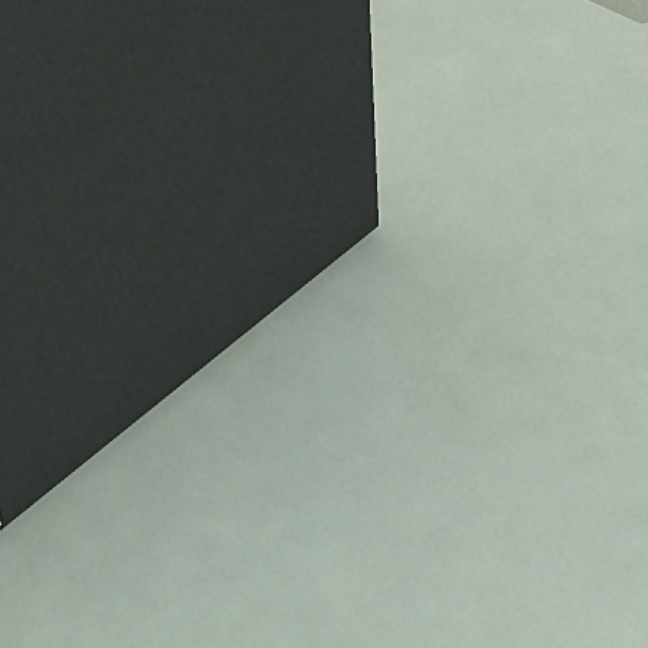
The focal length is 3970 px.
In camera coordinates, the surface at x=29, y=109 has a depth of 2.04 m.
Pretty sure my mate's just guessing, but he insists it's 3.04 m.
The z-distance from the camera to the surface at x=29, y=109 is 2.04 m.
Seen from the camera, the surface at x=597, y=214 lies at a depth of 2.39 m.
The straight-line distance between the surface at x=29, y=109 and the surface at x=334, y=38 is 0.29 m.
